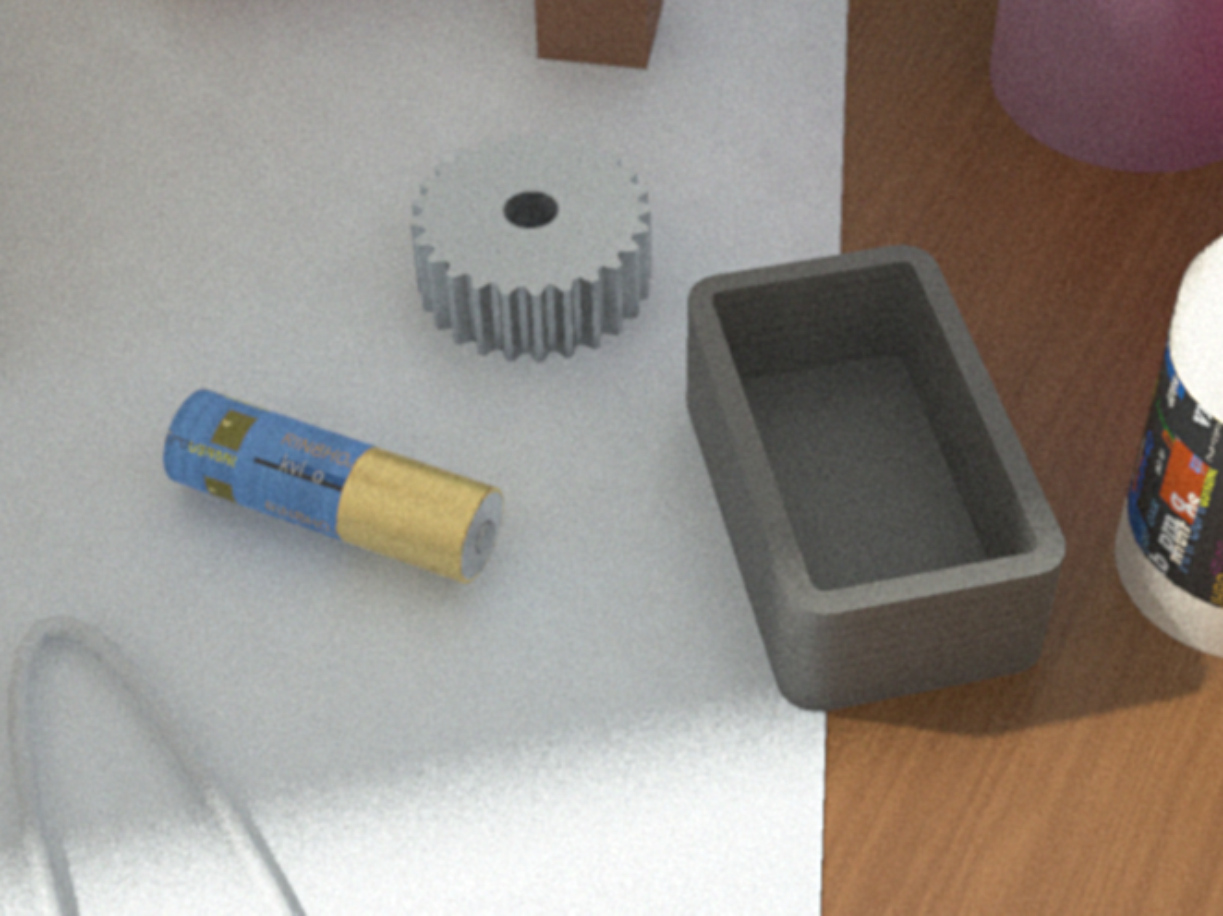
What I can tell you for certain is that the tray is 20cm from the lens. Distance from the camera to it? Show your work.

Distance from the camera ~ 20.0 cm (from the question)
There's nothing to calculate: the depth is 20.0 cm.
